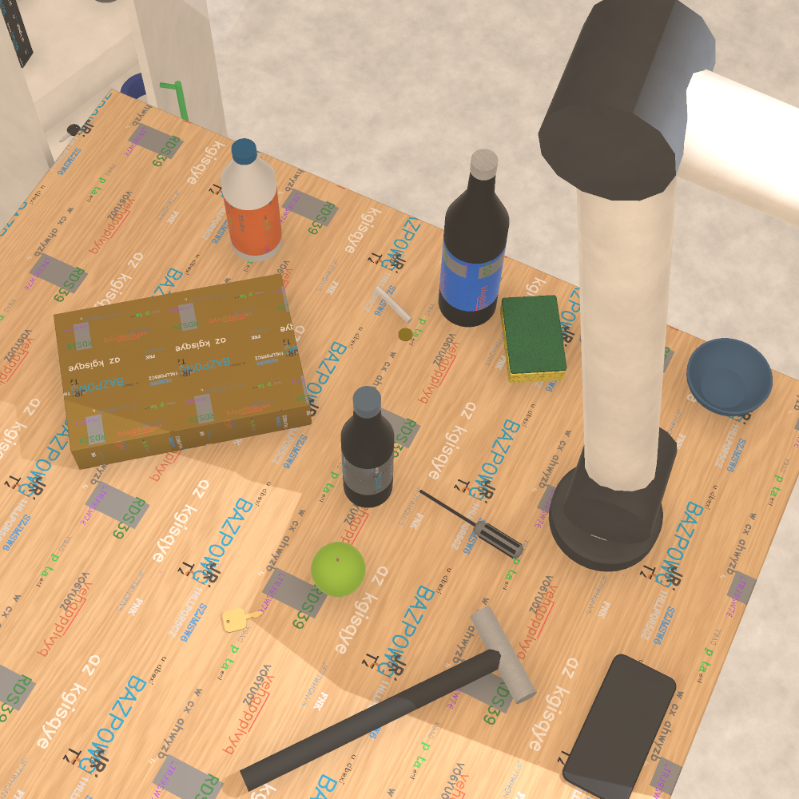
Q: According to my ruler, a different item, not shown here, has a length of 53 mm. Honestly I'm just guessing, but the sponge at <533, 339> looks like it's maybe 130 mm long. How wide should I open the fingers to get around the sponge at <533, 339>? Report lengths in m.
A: 0.07 m
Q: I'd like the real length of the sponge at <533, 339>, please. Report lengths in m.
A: 0.11 m
